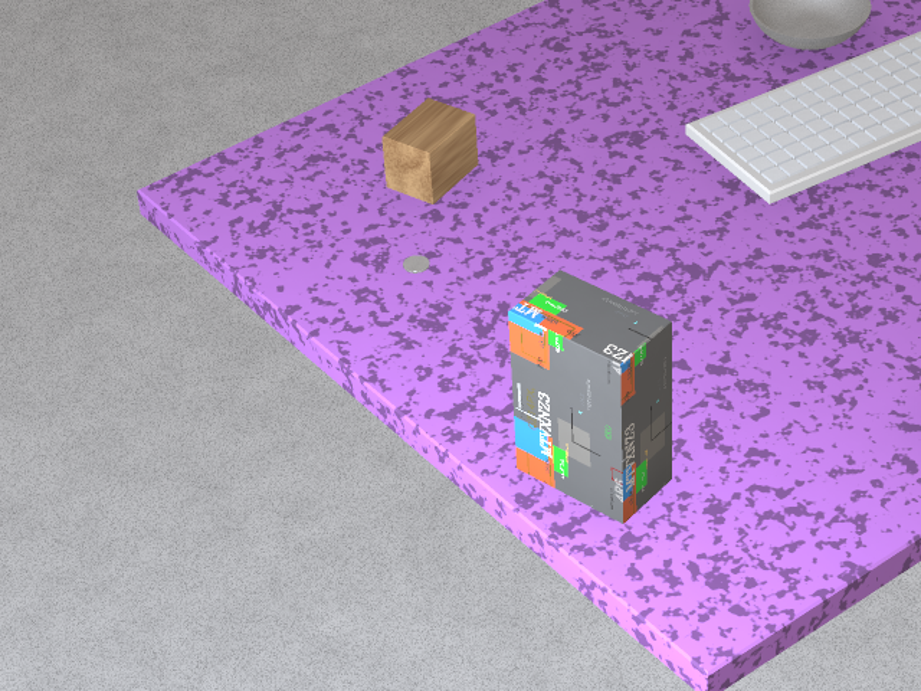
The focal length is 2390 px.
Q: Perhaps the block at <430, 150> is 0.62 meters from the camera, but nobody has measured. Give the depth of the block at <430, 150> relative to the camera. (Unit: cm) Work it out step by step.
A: Real size ≈ 9.9 cm
Edge pixels: (388, 187), (471, 114)
Apparent size = √((471 − 388)² + (187 − 114)²) = 111 px
Depth = focal length × real size ÷ apparent size = 2390 × 9.9 ÷ 111 = 213.2 cm
